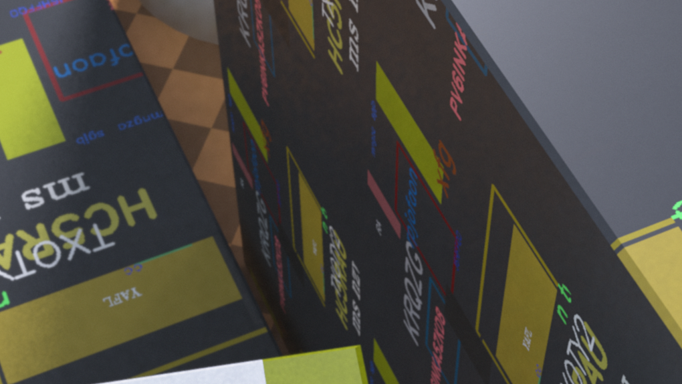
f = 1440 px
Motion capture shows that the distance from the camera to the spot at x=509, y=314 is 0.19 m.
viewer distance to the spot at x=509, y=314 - 0.19 m
